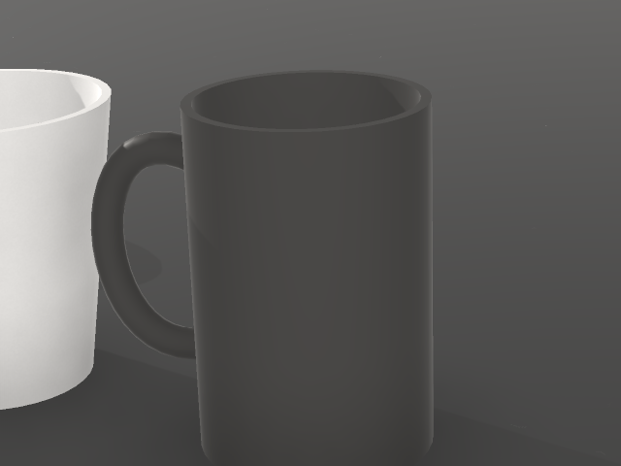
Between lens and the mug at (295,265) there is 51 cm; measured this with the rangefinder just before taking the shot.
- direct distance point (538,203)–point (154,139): 35 cm.
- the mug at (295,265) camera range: 51 cm.
